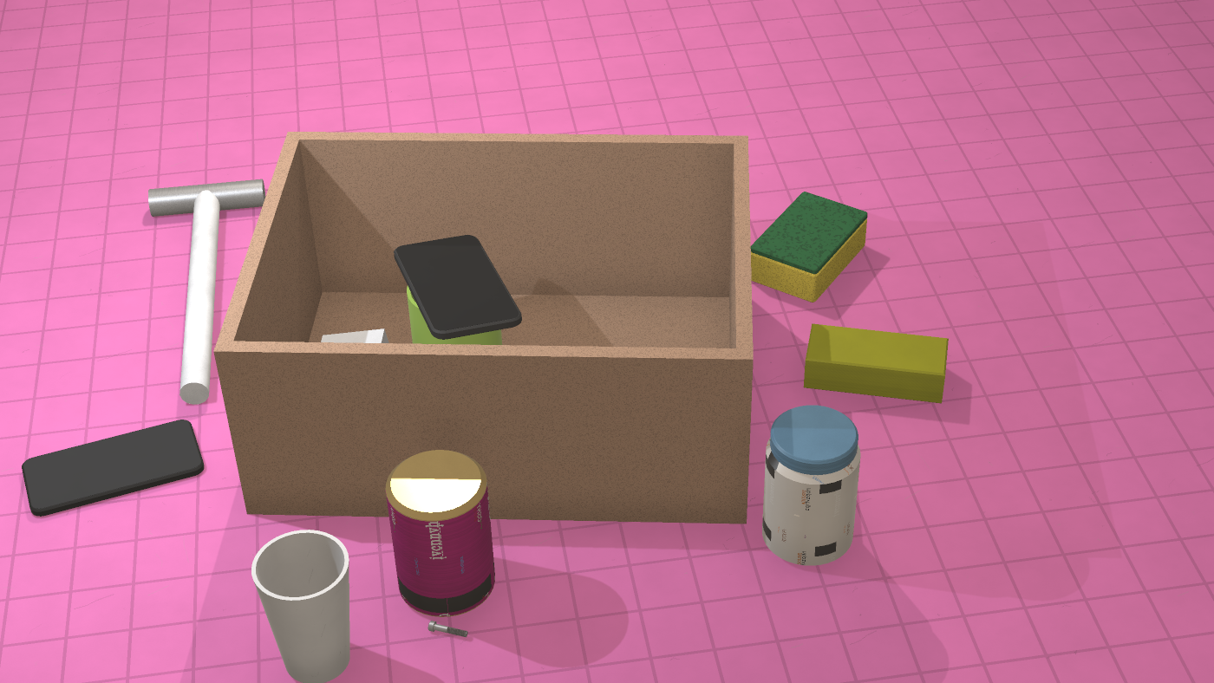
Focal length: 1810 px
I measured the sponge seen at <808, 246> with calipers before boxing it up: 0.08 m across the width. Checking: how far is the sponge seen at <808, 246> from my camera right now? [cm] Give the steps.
Real span ≈ 8.0 cm, as given
Edge pixels: (777, 218), (840, 273)
Span in the image = √((840 − 777)² + (273 − 218)²) = 84 px
Depth = focal length × real span ÷ span in the image = 1810 × 8.0 ÷ 84 = 172.4 cm
